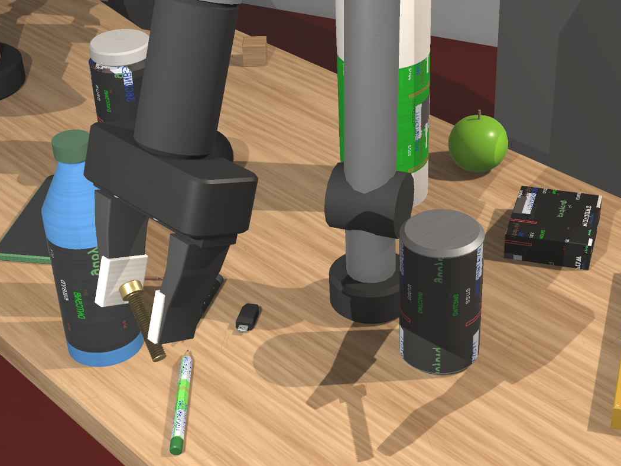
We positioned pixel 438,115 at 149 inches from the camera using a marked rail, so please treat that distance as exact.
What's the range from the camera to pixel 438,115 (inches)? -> 149 inches.
